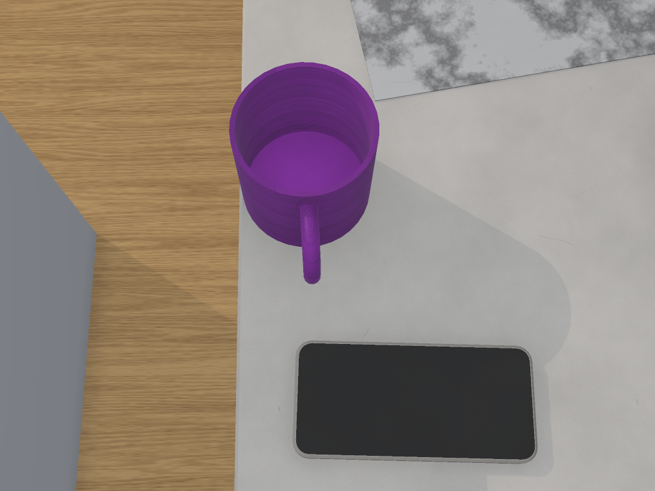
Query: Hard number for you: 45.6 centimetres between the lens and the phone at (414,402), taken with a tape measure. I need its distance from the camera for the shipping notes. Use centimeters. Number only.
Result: 45.6
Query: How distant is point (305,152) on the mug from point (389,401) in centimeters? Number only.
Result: 17.1
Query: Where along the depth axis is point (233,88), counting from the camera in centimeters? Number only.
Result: 157
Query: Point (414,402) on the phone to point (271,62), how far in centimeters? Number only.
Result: 25
